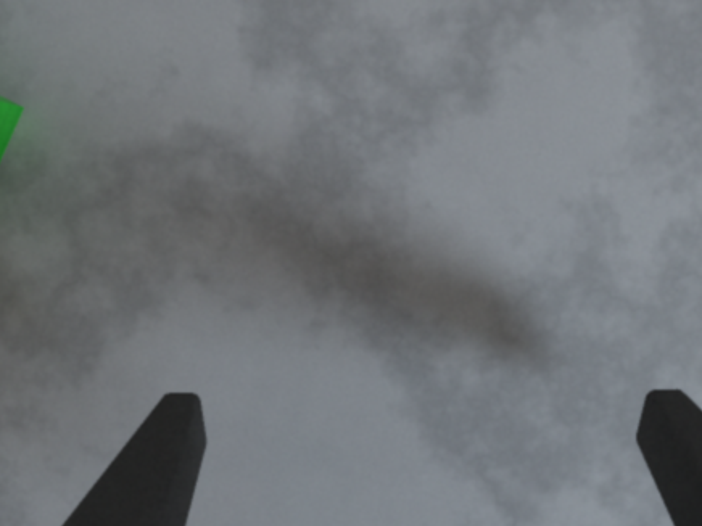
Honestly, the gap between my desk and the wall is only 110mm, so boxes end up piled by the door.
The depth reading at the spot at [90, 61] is 163mm.
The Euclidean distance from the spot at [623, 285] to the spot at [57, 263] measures 129mm.
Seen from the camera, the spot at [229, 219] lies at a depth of 164mm.
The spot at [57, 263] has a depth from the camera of 167mm.
